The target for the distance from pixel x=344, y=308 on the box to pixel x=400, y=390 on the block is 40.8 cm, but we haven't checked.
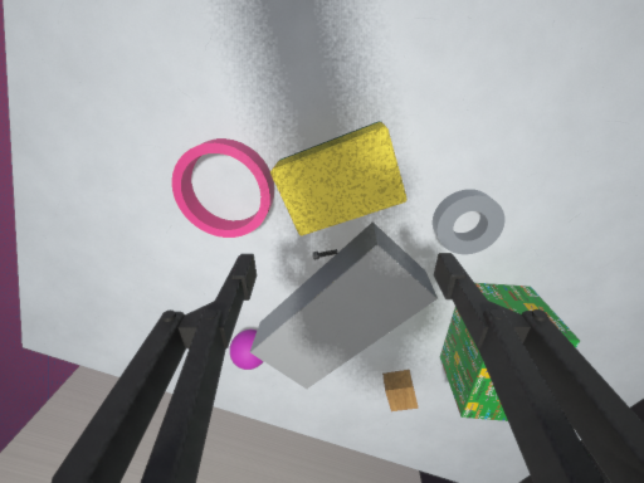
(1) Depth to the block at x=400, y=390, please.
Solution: about 40.2 cm
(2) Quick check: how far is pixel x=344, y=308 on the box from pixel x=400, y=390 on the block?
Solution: about 17.2 cm
